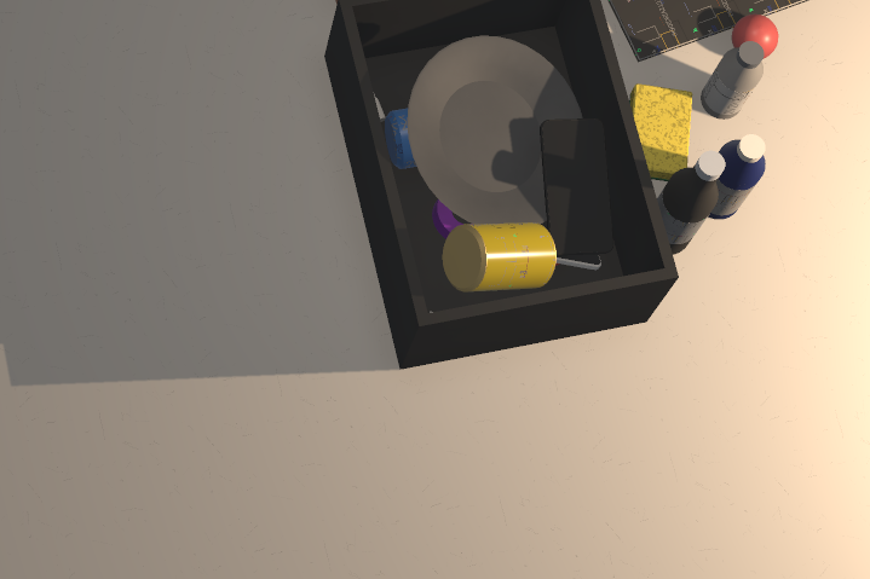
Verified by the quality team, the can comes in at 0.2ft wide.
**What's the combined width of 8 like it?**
1.6ft.

